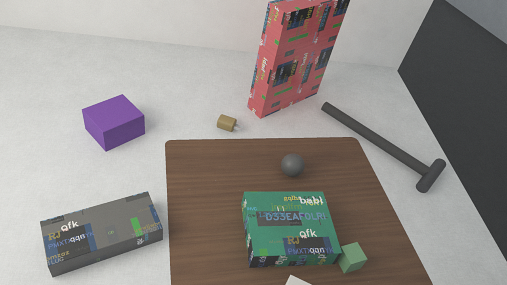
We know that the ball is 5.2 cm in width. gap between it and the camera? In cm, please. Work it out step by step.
Physical size ≈ 5.2 cm, as given
Opposite edges: (281, 165), (304, 165)
Size in pixels = 304 − 281 = 23 px
Focal length ≈ 380 px
Depth = focal length × physical size ÷ size in pixels = 380 × 5.2 ÷ 23 = 85.9 cm
